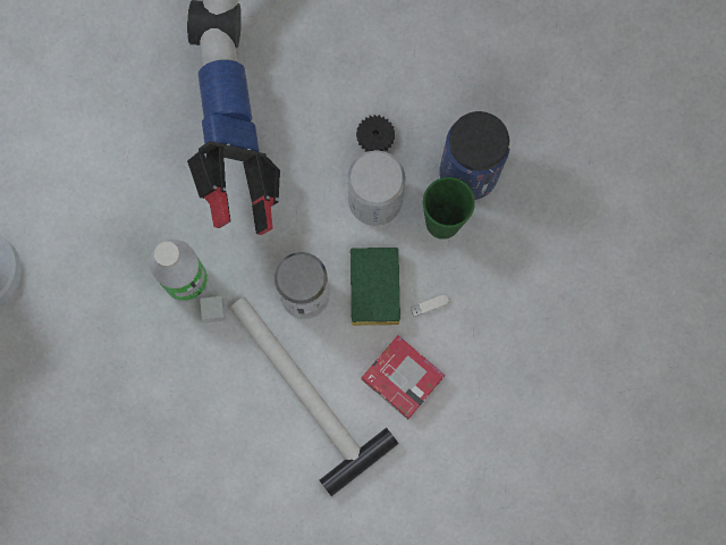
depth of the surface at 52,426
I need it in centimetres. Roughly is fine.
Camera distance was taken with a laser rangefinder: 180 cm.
180

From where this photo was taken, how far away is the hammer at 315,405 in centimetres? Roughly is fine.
178

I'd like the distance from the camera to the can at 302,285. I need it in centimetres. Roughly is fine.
170

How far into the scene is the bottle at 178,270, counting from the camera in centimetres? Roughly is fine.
168

